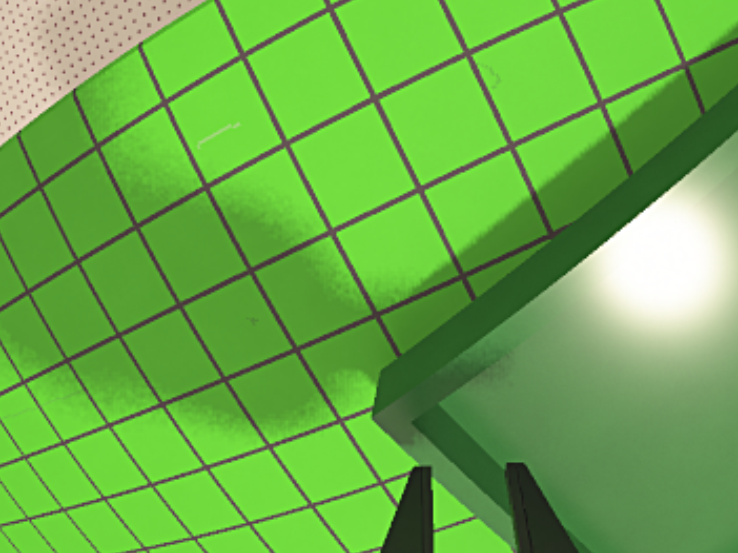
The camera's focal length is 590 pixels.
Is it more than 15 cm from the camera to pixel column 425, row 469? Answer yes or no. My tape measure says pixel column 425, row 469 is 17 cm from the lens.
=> Yes
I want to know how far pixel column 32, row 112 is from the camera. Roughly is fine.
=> About 138 cm
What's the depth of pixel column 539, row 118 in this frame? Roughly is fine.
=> About 18 cm
